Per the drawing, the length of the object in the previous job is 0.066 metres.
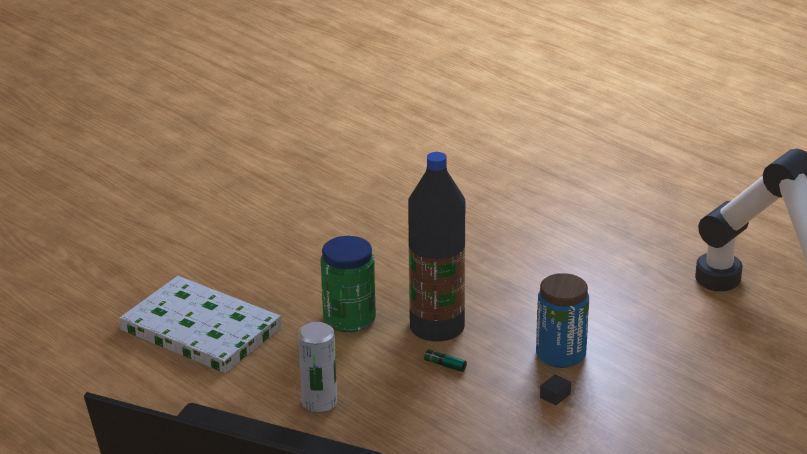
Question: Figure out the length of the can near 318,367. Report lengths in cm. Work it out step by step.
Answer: Depth: about 251.9 cm
Endpoints: (315, 321), (319, 411)
Apparent size = sqrt((319 - 315)^2 + (411 - 321)^2) = 90 px
Focal length: about 1710 px
Actual size = depth * apparent size / focal length = 251.9 * 90 / 1710 = 13.3 cm
